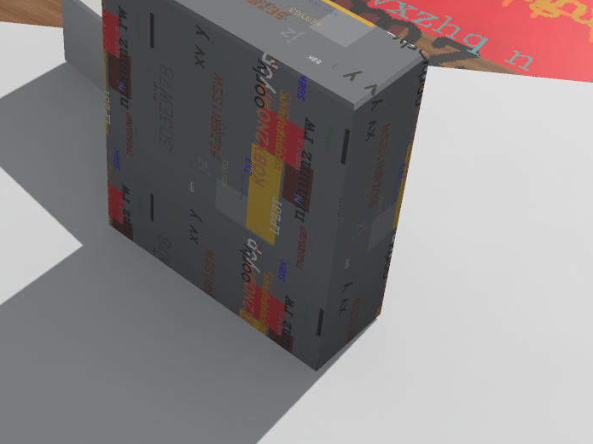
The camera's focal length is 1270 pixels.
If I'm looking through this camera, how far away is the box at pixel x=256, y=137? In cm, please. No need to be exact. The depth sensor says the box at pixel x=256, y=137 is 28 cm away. 28
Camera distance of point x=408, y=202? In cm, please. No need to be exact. 36
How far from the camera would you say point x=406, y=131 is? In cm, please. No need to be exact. 28
